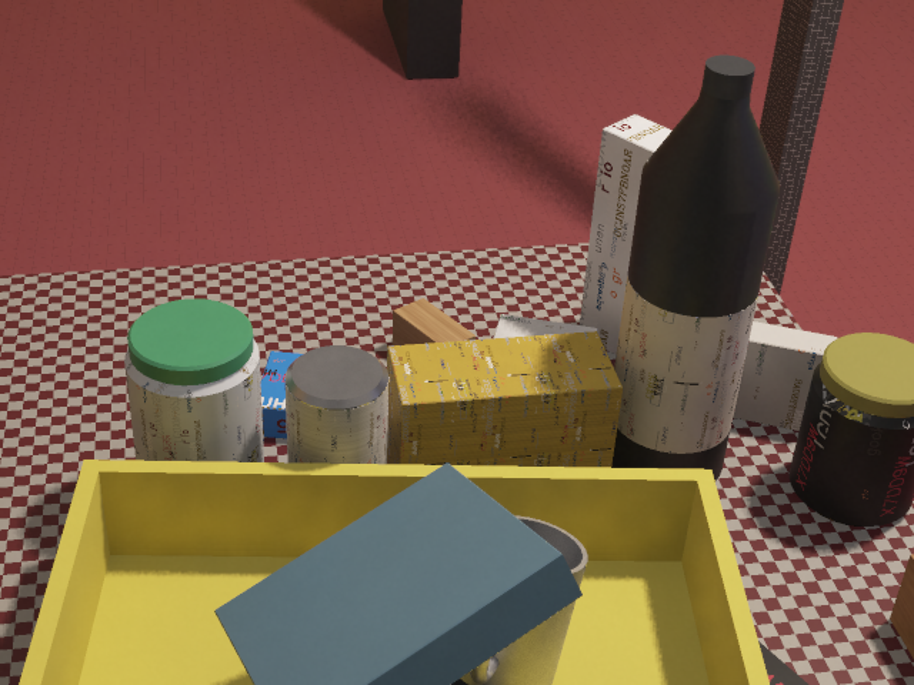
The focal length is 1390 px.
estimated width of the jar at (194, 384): 8 centimetres
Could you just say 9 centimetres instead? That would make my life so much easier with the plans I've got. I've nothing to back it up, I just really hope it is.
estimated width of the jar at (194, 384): 8 centimetres
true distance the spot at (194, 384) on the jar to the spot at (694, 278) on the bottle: 32 centimetres
